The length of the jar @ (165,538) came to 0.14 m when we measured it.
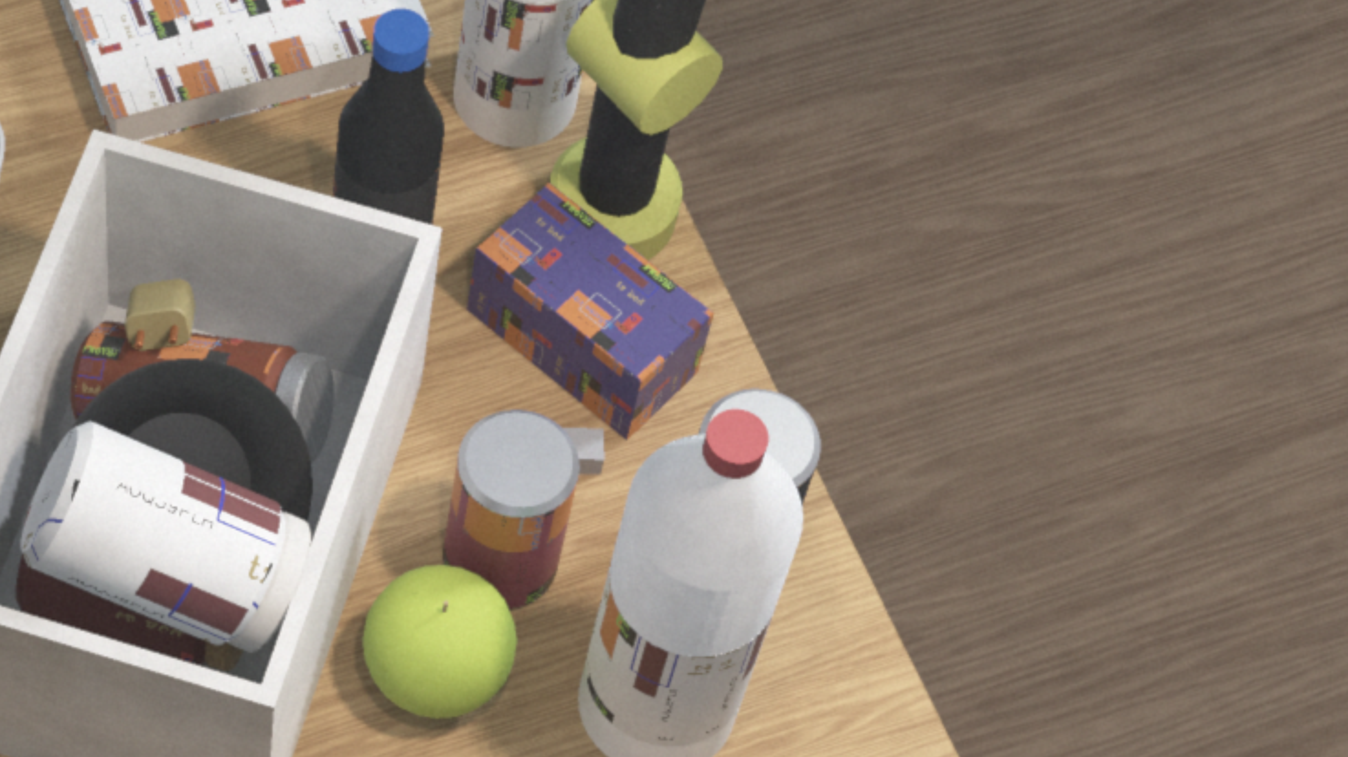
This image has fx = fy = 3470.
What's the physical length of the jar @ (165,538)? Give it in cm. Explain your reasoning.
Actual size = 14.0 cm, as given
Answer: 14.0 cm
